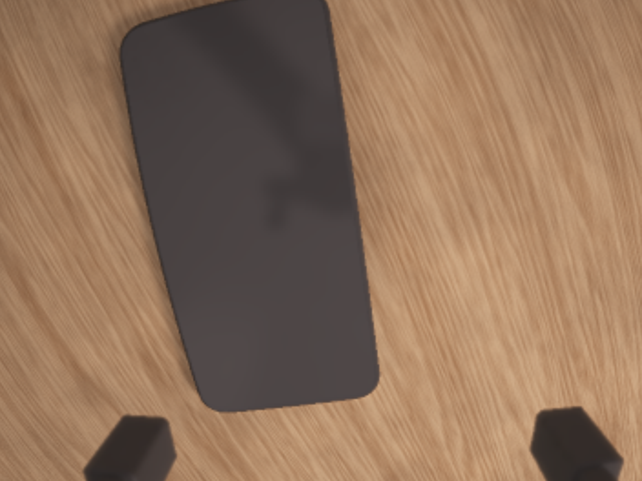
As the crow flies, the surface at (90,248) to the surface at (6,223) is 4.5 cm.
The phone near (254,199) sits 16.3 cm from the camera.
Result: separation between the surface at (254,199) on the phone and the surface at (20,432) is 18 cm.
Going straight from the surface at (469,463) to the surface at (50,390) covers 20.2 cm.
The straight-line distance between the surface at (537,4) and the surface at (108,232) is 18.2 cm.
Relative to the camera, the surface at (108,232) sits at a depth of 17.4 cm.
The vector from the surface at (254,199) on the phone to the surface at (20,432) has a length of 18 cm.
